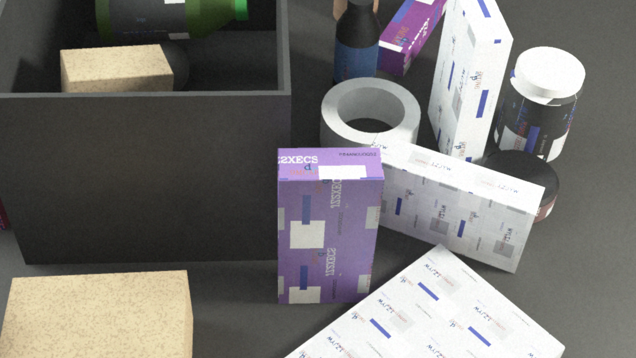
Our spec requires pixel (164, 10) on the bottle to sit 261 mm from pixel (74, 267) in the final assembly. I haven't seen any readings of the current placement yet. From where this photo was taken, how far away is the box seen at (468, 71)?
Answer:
794 mm.
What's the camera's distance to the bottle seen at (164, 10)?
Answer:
892 mm.
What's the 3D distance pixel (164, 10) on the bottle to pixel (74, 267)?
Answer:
301 mm.
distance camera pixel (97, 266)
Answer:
794 mm.
